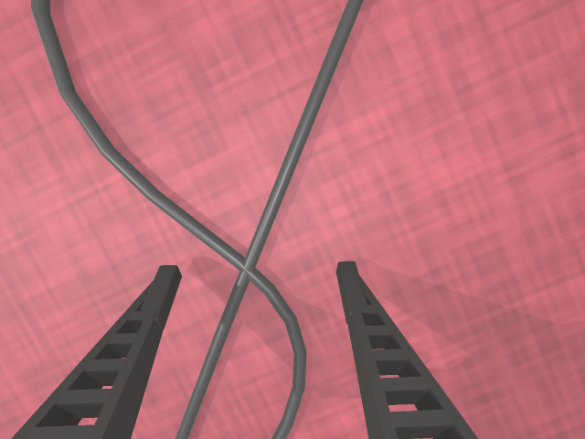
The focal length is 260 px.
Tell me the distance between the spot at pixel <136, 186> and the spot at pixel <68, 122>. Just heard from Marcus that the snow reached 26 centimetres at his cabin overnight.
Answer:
4.1 centimetres
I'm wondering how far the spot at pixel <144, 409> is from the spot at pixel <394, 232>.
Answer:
13.7 centimetres
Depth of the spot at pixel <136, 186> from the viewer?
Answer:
10.6 centimetres
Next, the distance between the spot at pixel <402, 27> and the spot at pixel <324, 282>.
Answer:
10.5 centimetres
